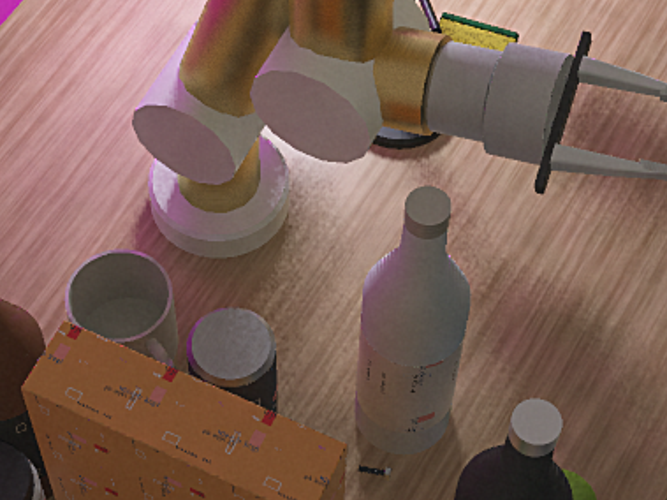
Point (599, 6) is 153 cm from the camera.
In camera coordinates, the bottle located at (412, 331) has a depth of 113 cm.
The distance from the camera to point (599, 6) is 153 cm.
